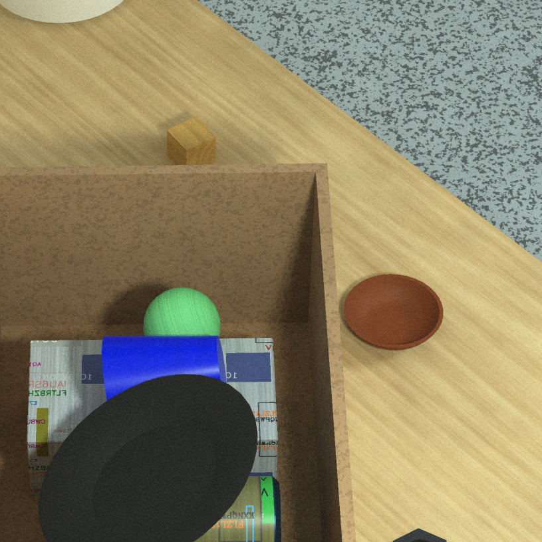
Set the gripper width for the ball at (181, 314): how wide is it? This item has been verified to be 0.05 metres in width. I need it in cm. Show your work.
Actual size ≈ 5.0 cm (as stated)
There's nothing to calculate: the width is 5.0 cm.
